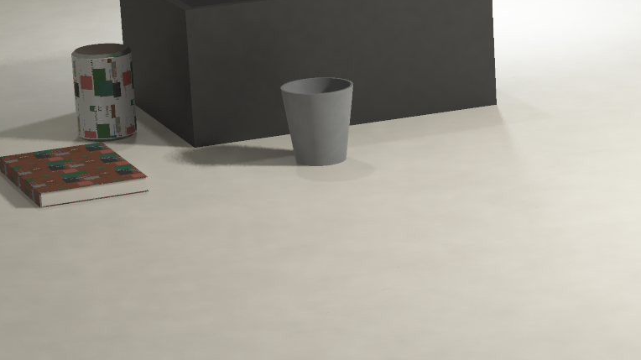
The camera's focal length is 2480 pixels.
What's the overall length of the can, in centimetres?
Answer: 12 centimetres
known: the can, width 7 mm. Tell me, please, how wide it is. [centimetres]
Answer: 7 mm can't be right. It looks like about 7 centimetres.
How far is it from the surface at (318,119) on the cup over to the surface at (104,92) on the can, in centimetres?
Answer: 32 centimetres
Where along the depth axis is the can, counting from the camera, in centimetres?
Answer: 305 centimetres
